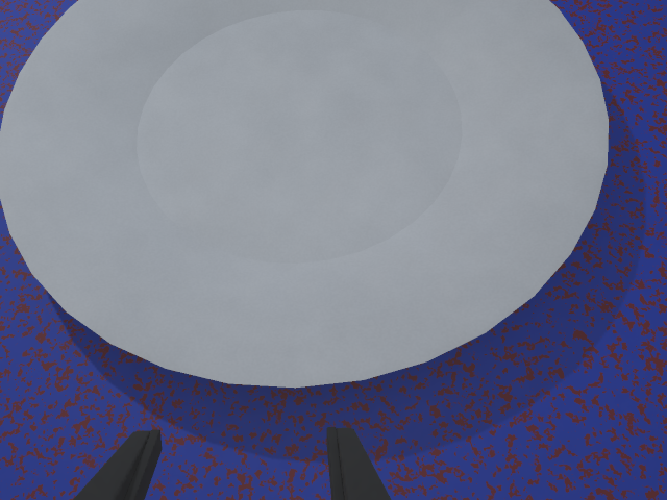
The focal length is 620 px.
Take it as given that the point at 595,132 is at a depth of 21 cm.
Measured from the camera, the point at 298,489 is 17.2 cm away.
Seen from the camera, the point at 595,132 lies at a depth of 21 cm.
